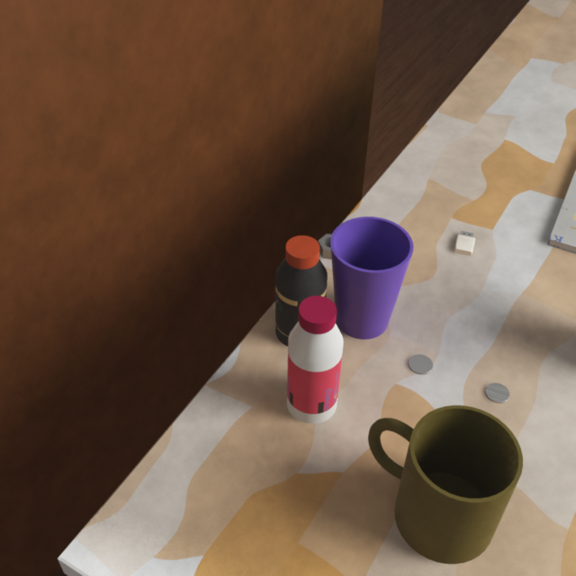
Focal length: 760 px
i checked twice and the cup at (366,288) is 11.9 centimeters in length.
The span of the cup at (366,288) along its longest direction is 11.9 centimeters.
